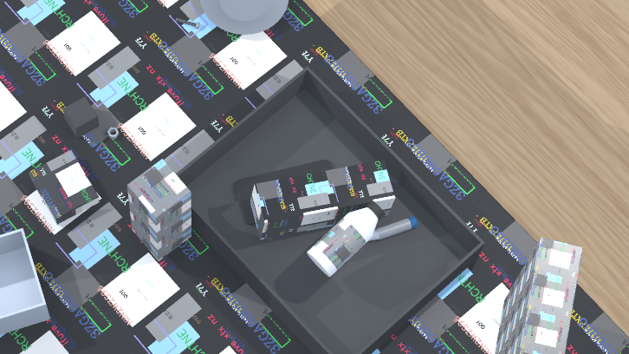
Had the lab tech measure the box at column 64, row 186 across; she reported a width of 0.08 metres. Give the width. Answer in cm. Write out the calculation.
Actual size = 8.0 cm, as given
Answer: 8.0 cm
